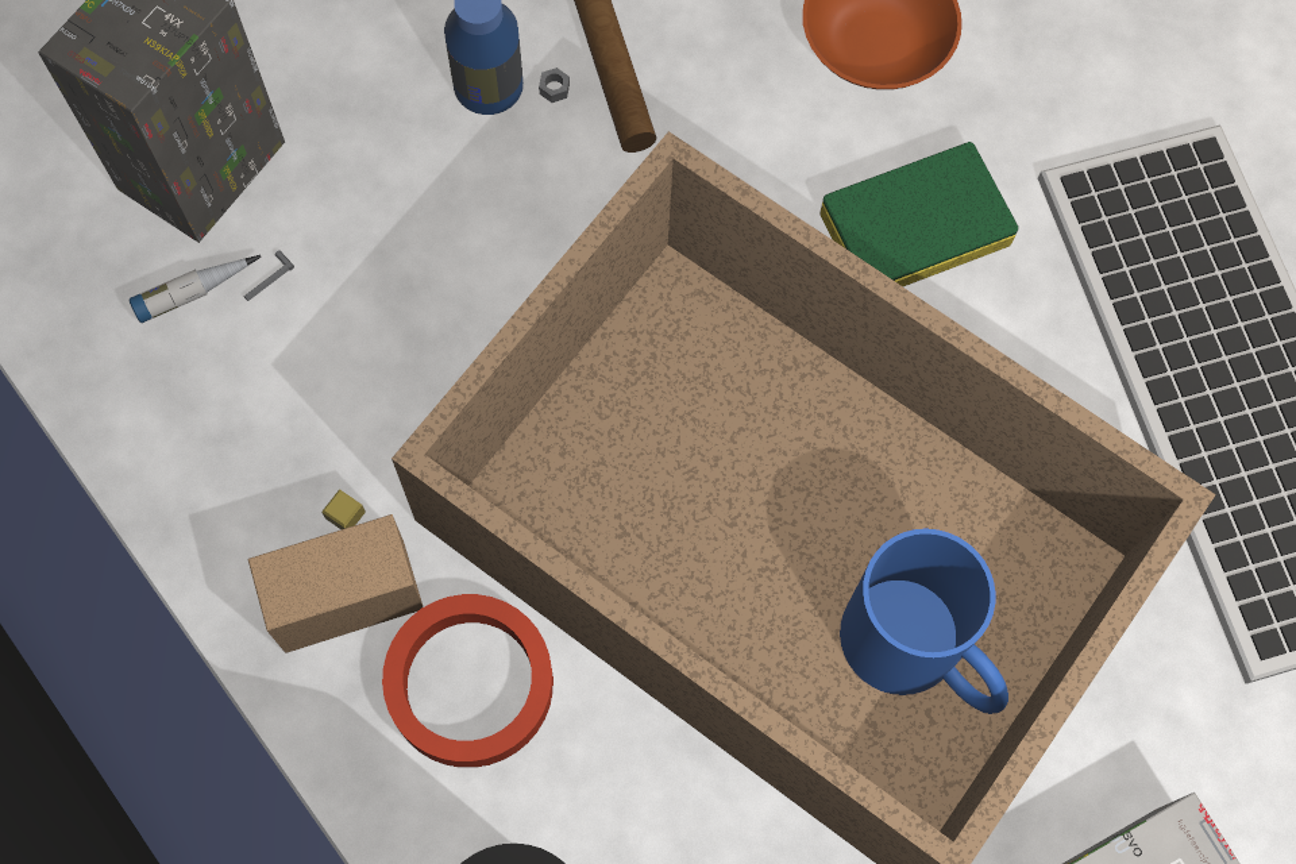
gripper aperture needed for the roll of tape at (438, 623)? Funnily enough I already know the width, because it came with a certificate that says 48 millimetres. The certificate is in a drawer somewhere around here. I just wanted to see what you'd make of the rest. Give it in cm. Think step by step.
True size = 4.8 cm (as stated)
No estimate is needed, so the answer is 4.8 cm.
